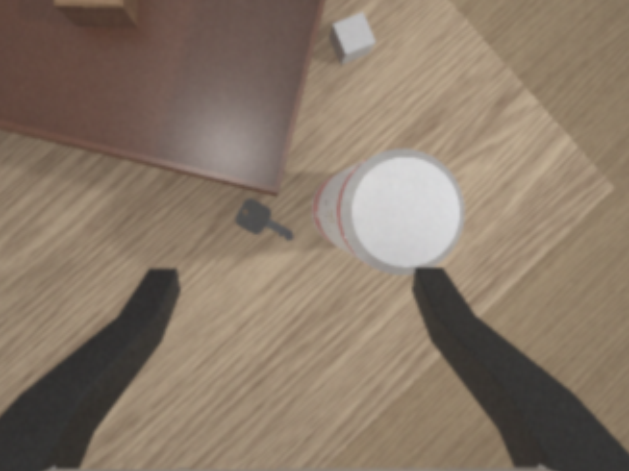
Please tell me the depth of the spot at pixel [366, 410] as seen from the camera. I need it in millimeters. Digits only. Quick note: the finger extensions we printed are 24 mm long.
321
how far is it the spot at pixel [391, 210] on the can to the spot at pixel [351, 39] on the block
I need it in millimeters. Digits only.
160
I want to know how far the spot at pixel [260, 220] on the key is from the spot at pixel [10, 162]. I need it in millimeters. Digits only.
177
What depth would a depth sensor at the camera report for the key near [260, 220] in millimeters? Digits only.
300
